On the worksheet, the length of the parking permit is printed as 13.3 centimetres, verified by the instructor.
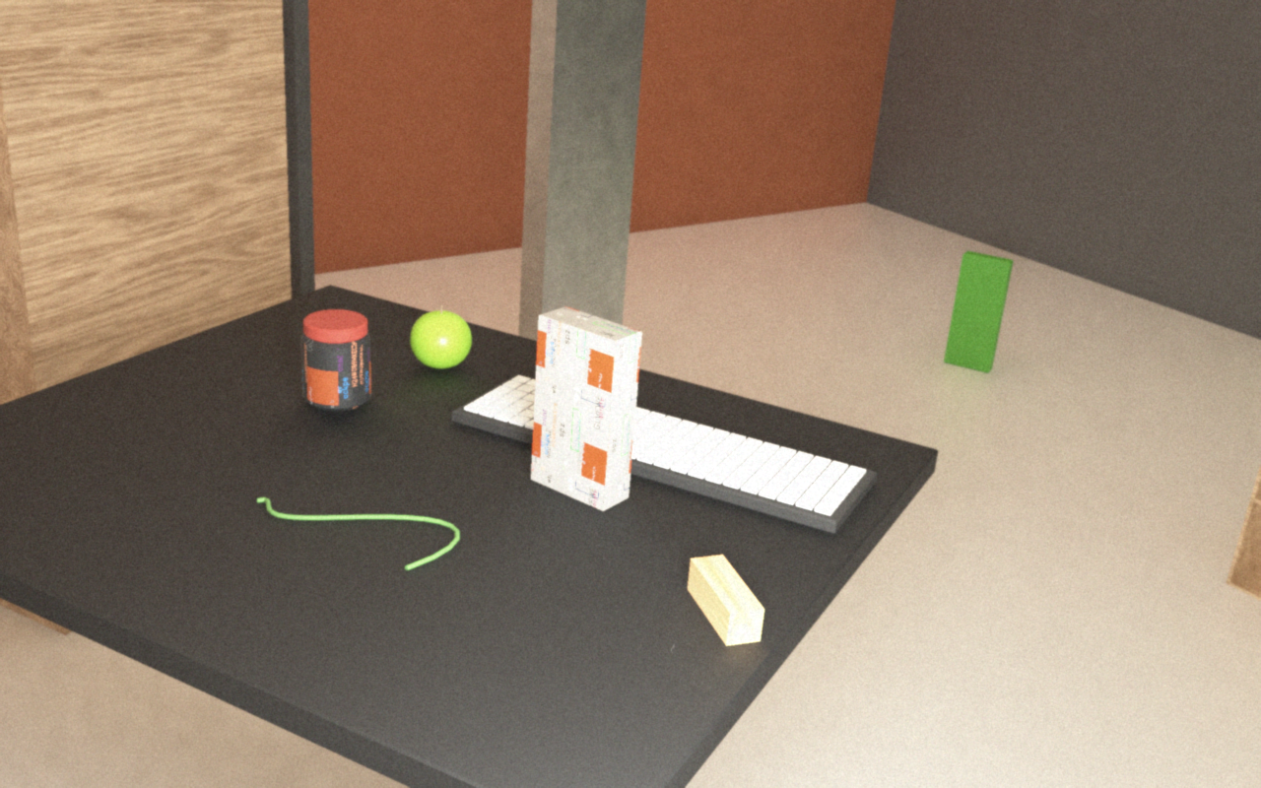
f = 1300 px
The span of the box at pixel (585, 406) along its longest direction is 17.9 centimetres.
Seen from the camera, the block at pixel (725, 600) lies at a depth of 105 centimetres.
